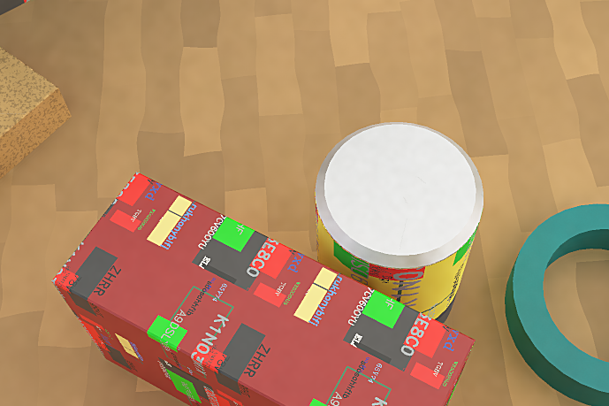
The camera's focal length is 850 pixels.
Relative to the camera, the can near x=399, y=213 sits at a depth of 14.3 in.
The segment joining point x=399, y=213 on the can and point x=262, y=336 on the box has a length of 3 in.
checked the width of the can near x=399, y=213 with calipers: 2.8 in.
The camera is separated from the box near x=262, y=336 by 13.5 in.
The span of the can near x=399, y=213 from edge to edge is 2.8 in.
